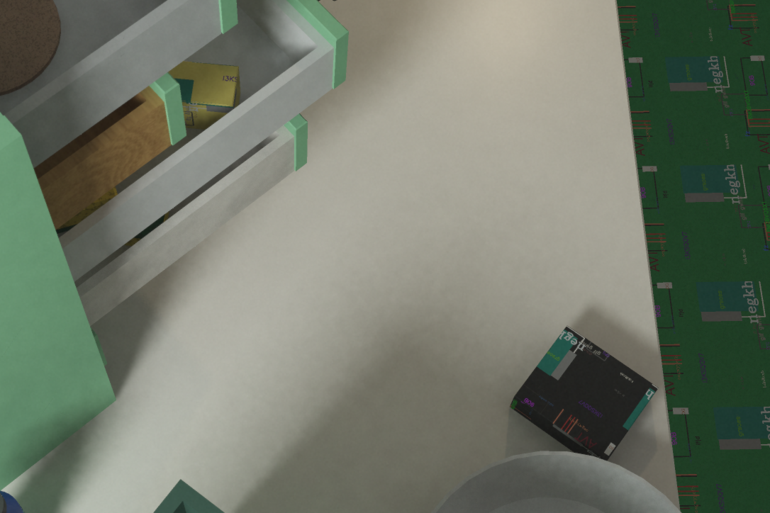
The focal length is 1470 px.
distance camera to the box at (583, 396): 119.3 centimetres
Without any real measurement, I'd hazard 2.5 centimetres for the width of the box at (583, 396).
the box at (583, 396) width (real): 8.8 centimetres
